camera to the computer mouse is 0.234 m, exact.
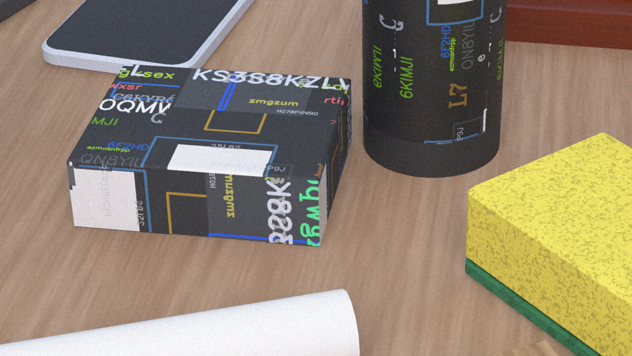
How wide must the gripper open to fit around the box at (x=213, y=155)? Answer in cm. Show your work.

Depth ≈ 57.2 cm
Edge pixels: (78, 141), (344, 163)
Apparent span = √((344 − 78)² + (163 − 141)²) = 267 px
Focal length ≈ 1570 px
Real span = depth × apparent span ÷ focal length = 57.2 × 267 ÷ 1570 = 9.7 cm
